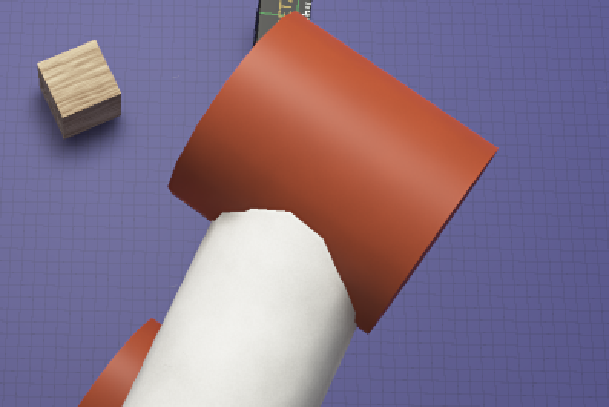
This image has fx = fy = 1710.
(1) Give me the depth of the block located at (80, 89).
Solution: 115.5 cm.
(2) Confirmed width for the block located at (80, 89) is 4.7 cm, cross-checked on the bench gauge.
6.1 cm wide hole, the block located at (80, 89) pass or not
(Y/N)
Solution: Y.
